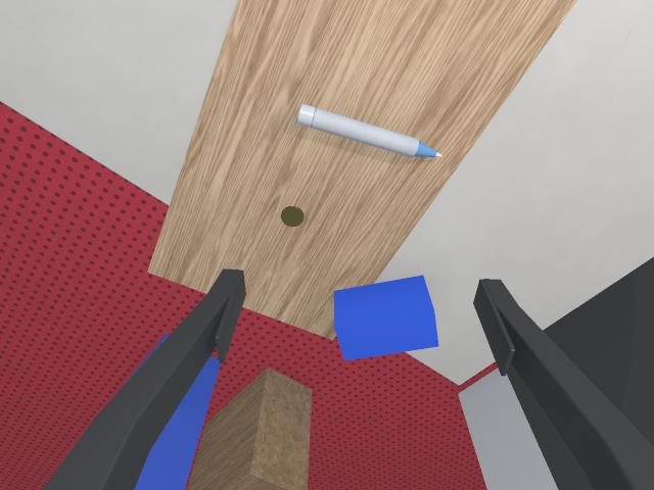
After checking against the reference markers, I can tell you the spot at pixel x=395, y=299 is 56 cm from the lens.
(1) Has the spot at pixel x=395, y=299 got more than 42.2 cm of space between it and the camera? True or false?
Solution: true
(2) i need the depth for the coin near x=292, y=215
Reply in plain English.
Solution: The distance from the camera to the coin near x=292, y=215 is 53.6 cm.
